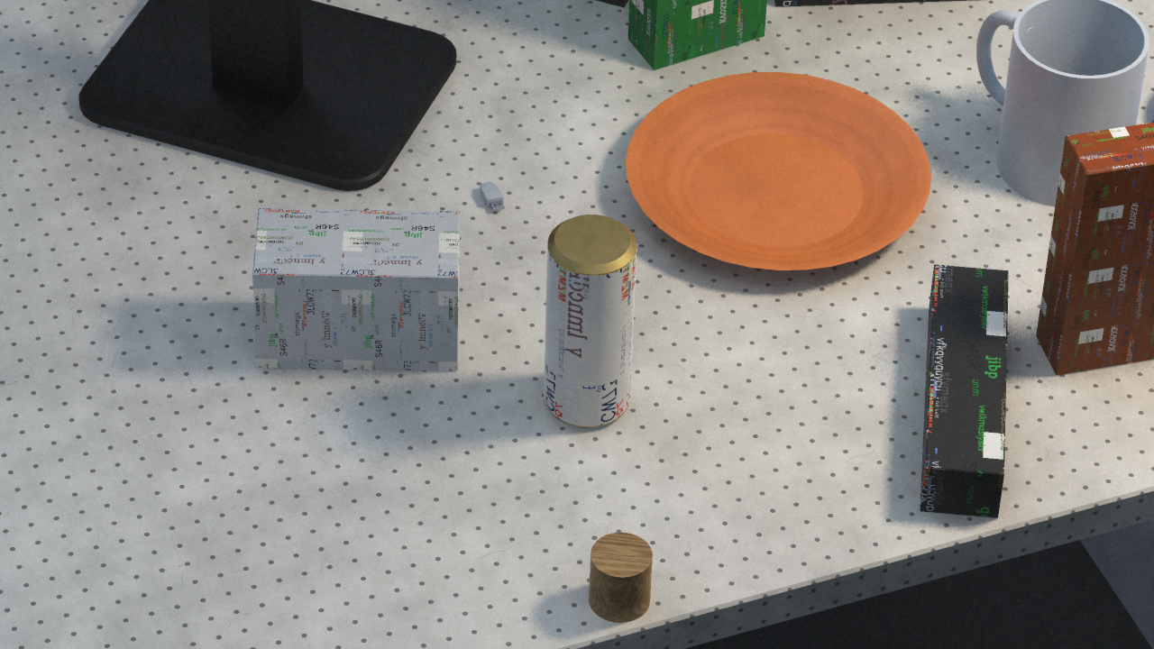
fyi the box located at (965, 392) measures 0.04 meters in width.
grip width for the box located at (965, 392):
0.04 meters.
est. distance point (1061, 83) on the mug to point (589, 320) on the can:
0.31 meters.
